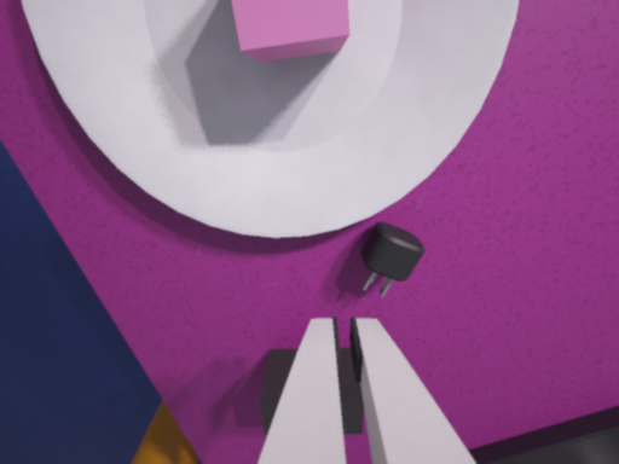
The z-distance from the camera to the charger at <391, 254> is 17.7 cm.
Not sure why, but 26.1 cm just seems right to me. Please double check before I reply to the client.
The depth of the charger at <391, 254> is 17.7 cm.
